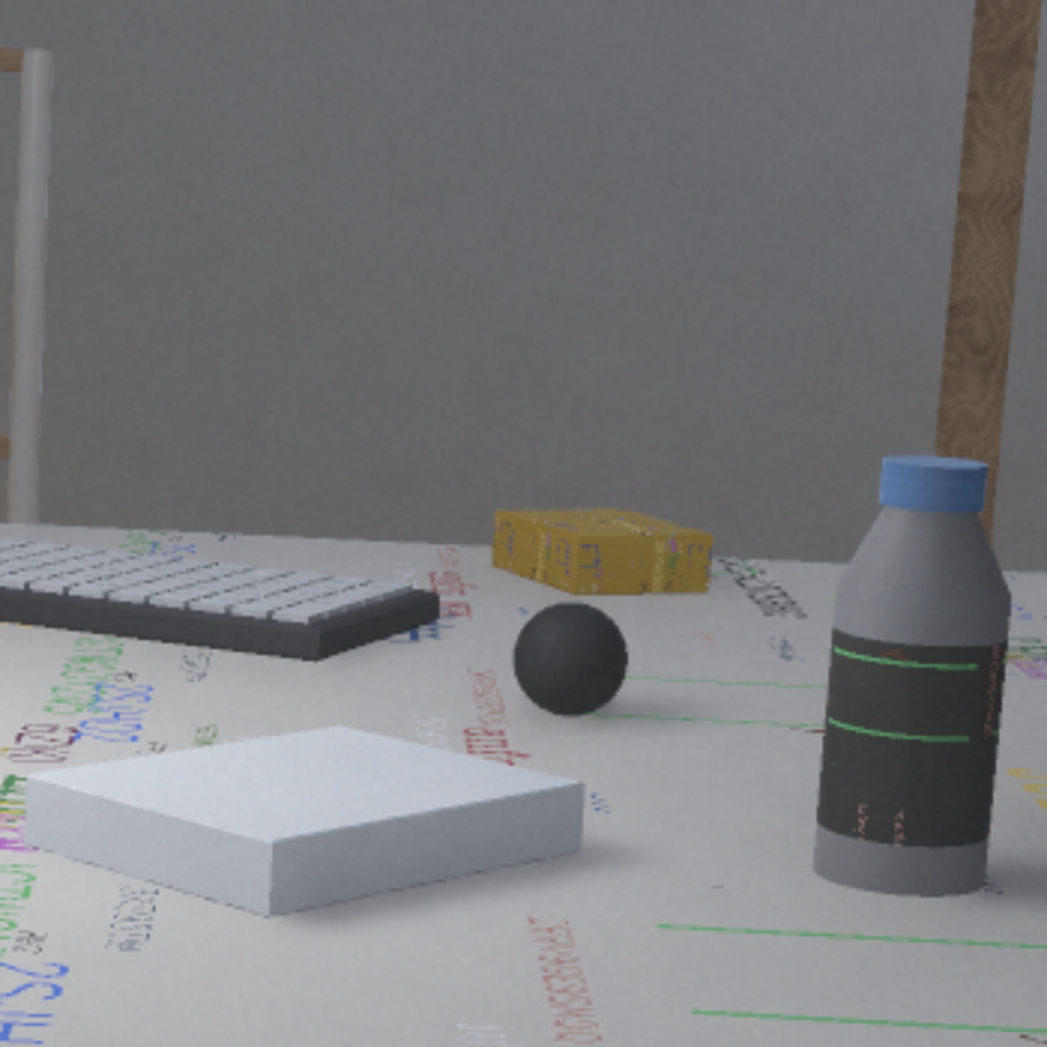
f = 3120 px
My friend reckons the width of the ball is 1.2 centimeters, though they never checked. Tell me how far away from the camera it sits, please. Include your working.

True size ≈ 4.1 cm
Edges: (531, 699), (609, 620)
Apparent size = √((609 - 531)² + (699 - 620)²) = 111 px
Distance = focal length · true size / apparent size = 3120 · 4.1 / 111 = 115.2 cm
